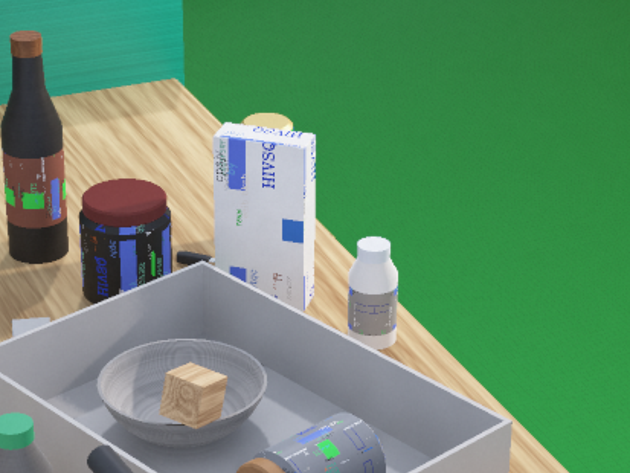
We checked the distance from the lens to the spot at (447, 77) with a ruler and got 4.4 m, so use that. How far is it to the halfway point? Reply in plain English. Going by the figure you gave, it's 2.2 m.
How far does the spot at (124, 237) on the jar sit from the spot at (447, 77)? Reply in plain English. 2.8 m
